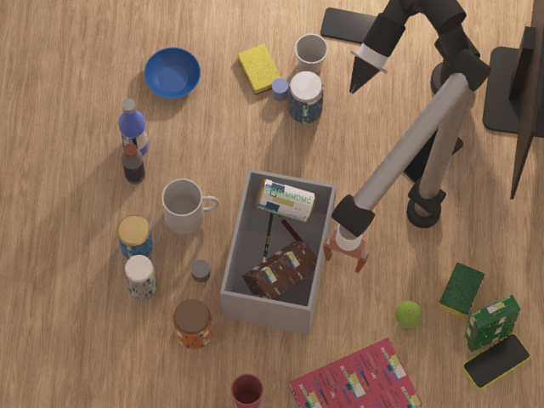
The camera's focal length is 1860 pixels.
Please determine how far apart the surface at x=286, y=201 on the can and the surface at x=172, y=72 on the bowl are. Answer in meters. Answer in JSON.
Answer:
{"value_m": 0.52}
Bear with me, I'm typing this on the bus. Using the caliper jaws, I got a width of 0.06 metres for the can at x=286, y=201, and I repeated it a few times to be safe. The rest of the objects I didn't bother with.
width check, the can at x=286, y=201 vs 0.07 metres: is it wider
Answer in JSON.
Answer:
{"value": false}
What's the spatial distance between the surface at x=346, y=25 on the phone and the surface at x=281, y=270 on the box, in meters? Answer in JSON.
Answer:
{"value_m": 0.64}
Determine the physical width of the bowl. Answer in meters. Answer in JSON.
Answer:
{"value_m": 0.12}
